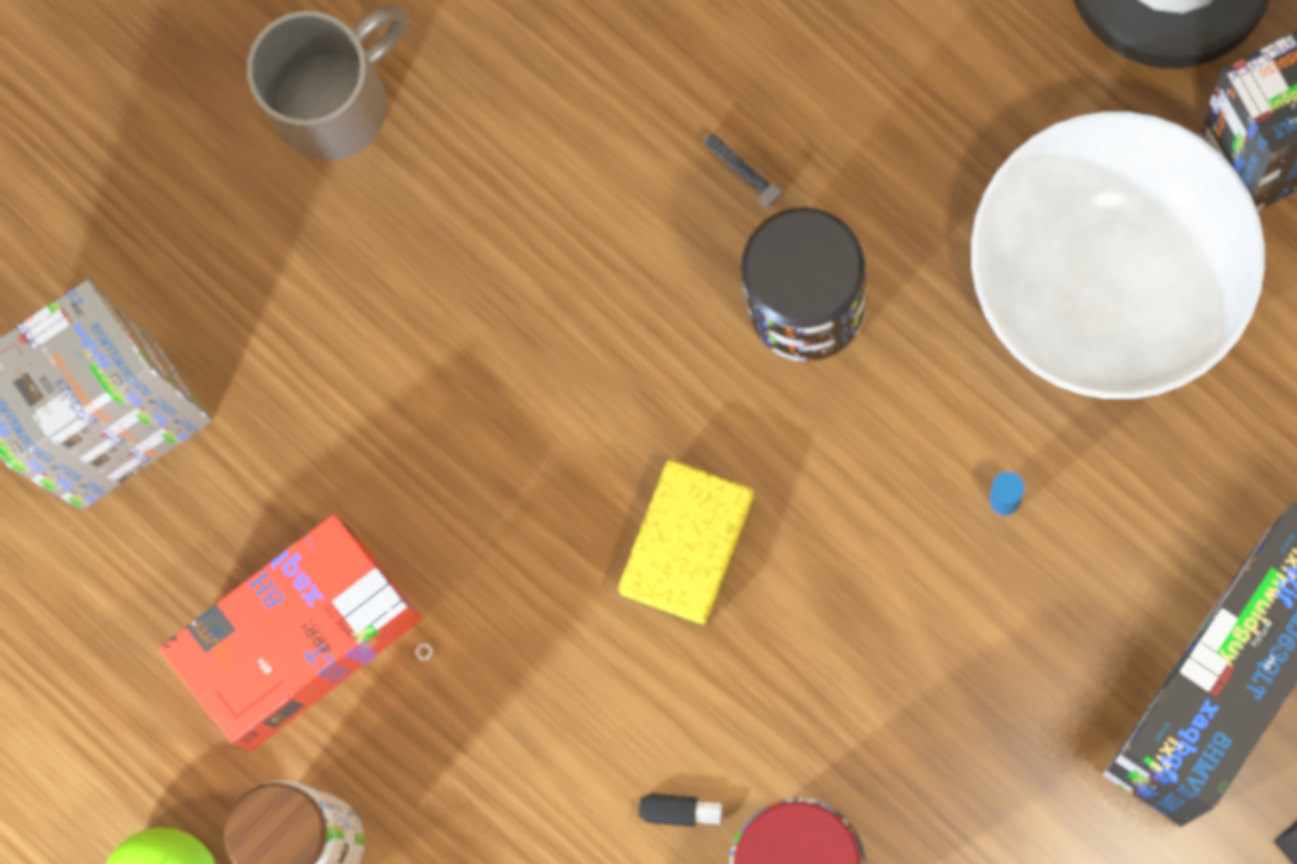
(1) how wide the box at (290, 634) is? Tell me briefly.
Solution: Around 0.08 m across.
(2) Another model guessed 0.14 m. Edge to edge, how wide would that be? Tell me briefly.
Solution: Around 0.08 m across.
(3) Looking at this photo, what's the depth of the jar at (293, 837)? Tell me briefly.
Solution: It's about 1.82 m away.
